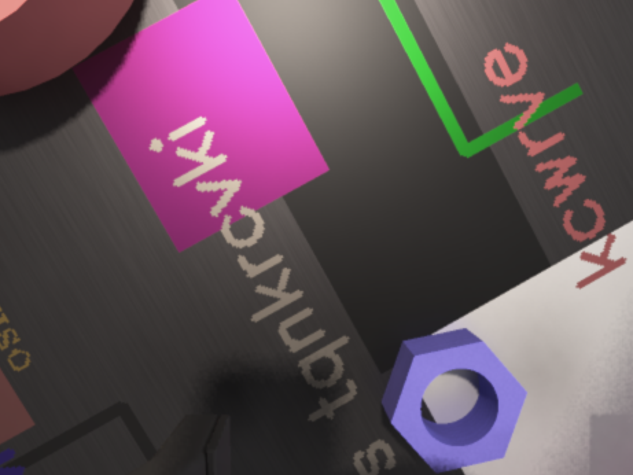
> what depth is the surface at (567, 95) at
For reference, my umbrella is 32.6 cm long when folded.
About 18.8 cm.
